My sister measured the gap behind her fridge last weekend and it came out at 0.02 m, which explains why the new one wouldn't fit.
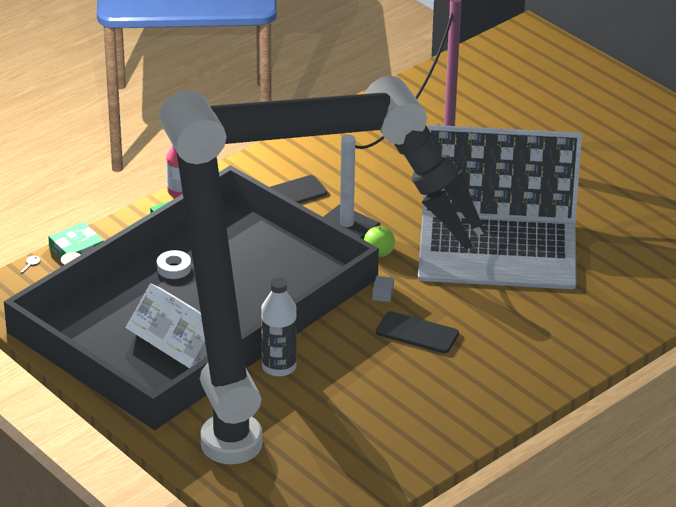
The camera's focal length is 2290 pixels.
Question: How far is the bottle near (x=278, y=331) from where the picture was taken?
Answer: 4.14 m

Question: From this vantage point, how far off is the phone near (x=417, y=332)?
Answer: 4.3 m

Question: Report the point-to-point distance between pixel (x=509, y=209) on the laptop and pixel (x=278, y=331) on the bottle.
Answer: 0.66 m

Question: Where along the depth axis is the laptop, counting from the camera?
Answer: 4.57 m

